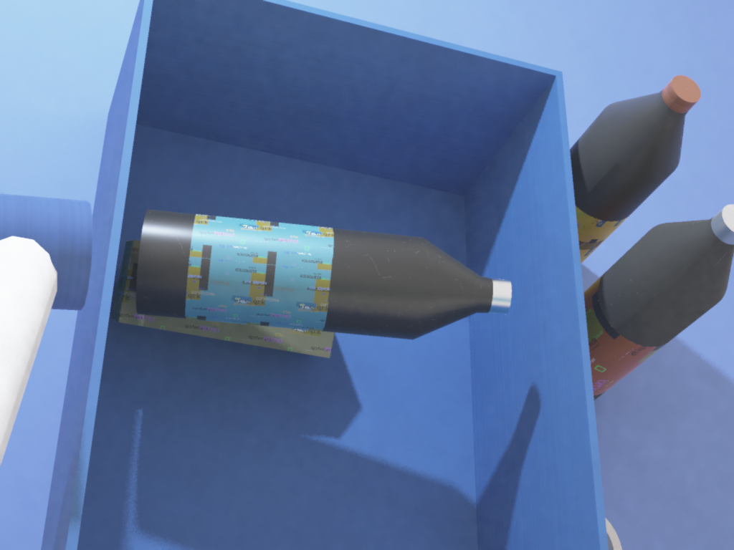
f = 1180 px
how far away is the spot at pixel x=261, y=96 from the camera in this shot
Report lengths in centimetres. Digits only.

116.3

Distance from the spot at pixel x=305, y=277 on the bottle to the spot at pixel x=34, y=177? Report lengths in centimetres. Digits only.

33.8

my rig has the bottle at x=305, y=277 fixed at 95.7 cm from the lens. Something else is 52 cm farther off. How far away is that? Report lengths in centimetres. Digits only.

147.7

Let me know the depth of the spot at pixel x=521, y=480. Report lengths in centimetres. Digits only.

104.4

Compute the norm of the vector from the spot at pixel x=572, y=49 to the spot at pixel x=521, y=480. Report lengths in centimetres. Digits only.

65.9

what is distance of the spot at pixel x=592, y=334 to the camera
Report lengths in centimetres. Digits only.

111.5

